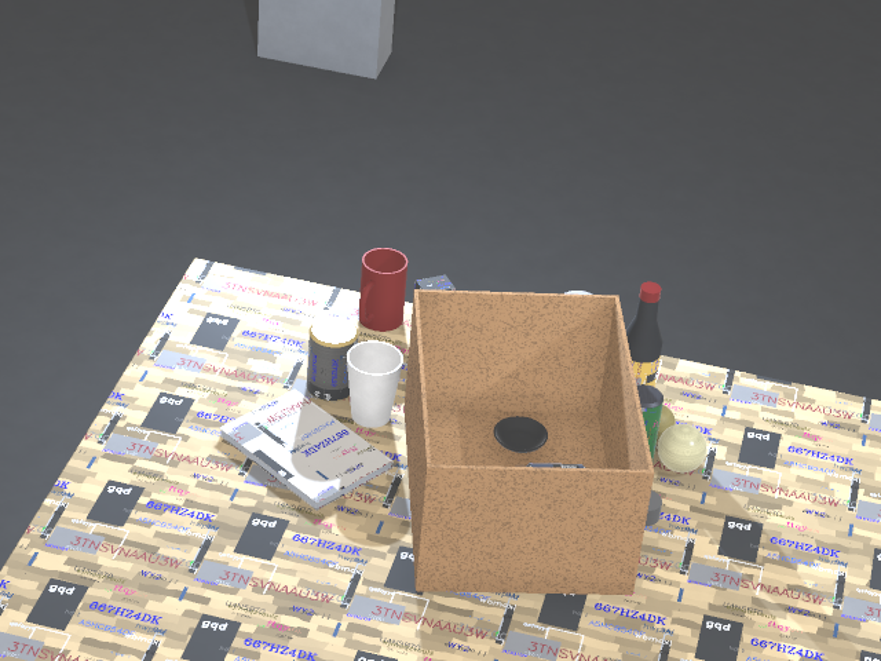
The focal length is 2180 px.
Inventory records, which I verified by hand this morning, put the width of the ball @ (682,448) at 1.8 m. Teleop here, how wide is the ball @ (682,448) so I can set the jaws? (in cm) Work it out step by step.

1.8 m can't be right, so I'll go by the picture.
Distance from the camera ≈ 318.0 cm
Opposite edges: (658, 448), (706, 448)
Apparent size = 706 - 658 = 48 px
Physical size = distance from the camera · apparent size / focal length = 318.0 · 48 / 2180 = 7.0 cm
